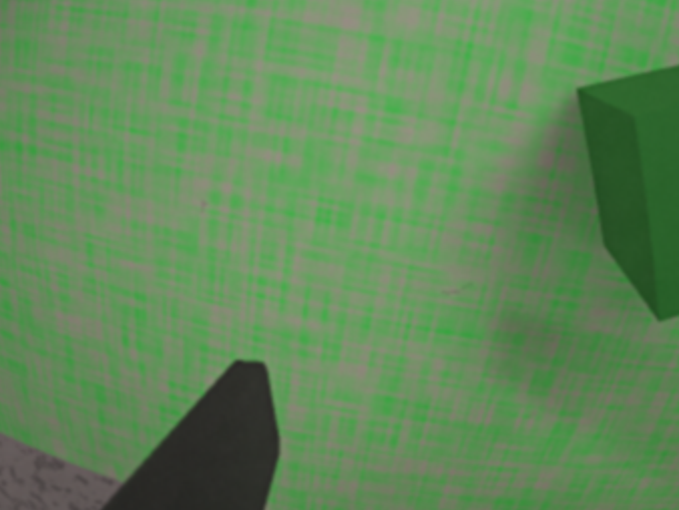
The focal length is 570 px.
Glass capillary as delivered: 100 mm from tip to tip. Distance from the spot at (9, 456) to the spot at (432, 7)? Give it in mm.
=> 231 mm
